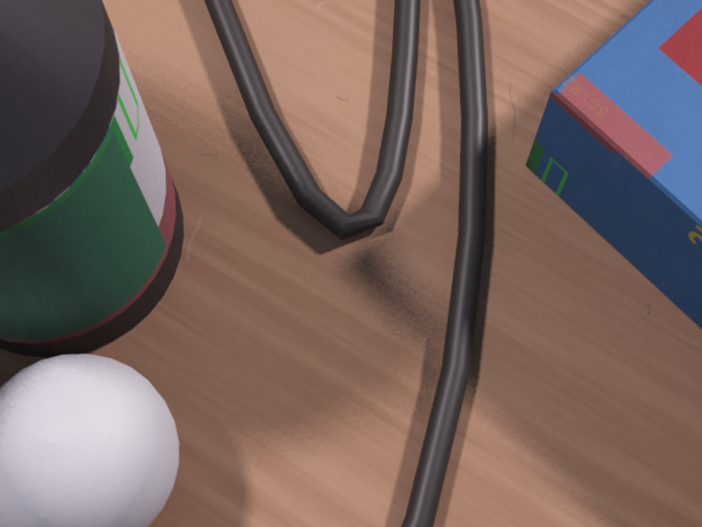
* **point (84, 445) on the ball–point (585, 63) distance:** 5 in
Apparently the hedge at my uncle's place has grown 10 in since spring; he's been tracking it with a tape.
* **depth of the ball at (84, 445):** 10 in
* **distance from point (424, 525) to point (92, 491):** 3 in
